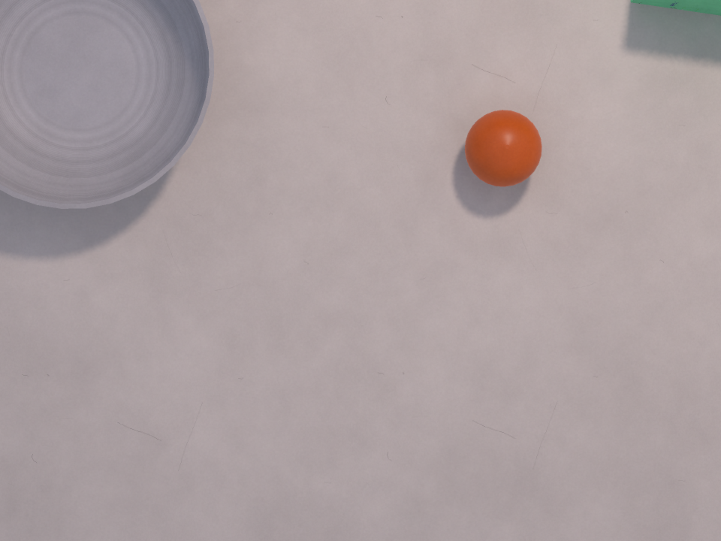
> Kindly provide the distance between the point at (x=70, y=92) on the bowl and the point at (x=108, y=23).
4.8 cm.
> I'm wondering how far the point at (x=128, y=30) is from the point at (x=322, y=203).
16 cm.
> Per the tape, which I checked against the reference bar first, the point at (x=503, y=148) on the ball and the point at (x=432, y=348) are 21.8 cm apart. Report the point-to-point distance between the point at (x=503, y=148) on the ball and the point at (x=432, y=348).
21.8 cm.
